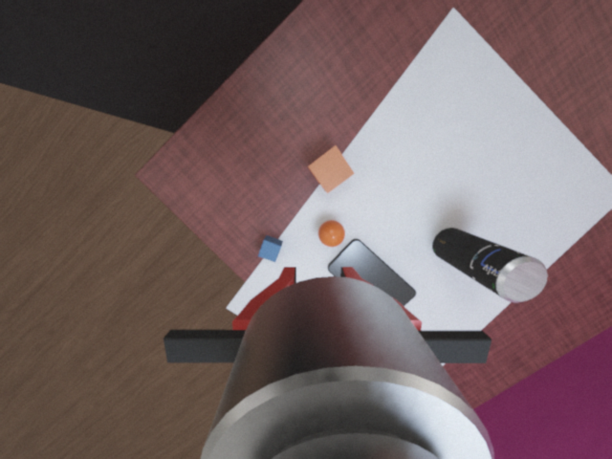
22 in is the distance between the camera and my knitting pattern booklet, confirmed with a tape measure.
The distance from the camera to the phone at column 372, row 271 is 15 in.
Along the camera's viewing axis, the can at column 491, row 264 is 10 in out.
